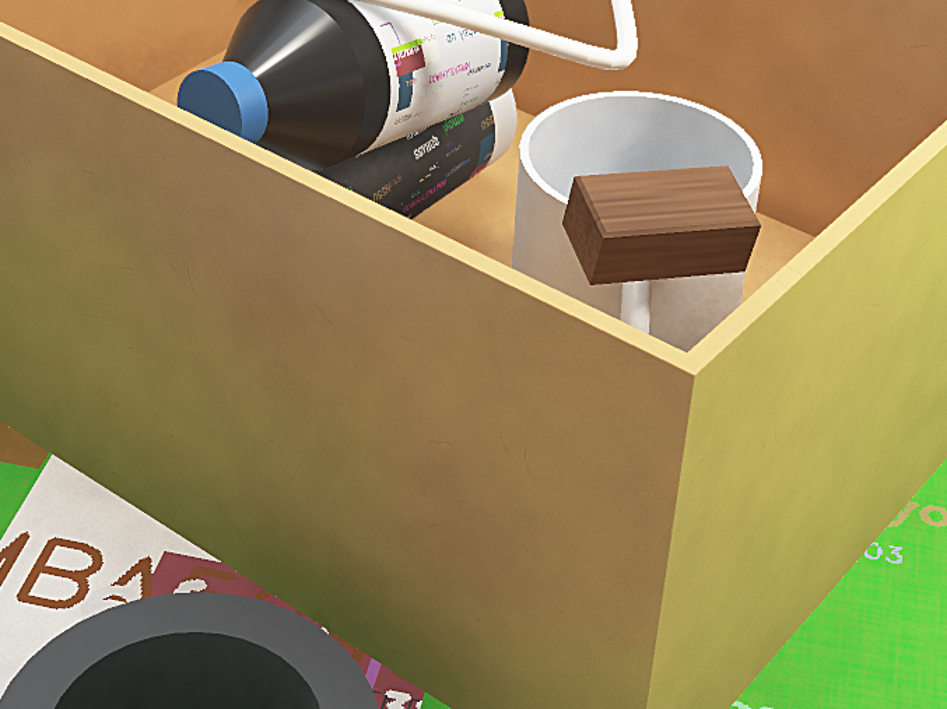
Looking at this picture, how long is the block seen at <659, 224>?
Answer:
0.062 m.
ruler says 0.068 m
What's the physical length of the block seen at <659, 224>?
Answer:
0.068 m.
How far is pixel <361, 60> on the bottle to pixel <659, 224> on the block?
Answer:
0.13 m.
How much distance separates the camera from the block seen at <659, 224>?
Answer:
0.67 m.
